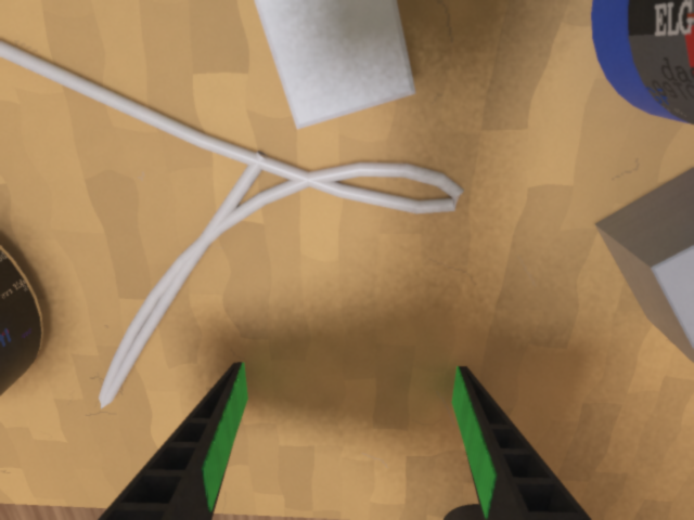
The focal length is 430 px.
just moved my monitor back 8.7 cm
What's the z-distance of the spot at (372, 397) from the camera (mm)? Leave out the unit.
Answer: 146
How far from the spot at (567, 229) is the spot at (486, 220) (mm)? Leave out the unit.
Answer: 22
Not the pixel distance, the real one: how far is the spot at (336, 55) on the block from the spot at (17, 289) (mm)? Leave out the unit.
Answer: 113
